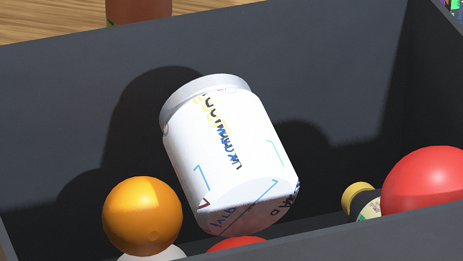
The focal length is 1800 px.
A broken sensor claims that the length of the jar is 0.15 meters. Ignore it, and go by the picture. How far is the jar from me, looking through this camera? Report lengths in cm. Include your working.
True span ≈ 12.2 cm
Endpoints: (195, 79), (260, 230)
Span in the image = √((260 − 195)² + (230 − 79)²) = 164 px
Depth = focal length × true span ÷ span in the image = 1800 × 12.2 ÷ 164 = 133.9 cm
